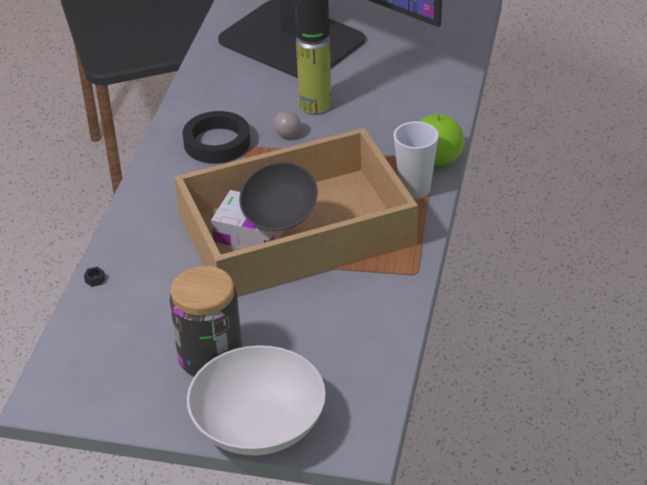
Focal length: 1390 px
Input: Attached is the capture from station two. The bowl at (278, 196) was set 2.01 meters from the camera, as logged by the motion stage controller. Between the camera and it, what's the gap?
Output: 2.01 meters
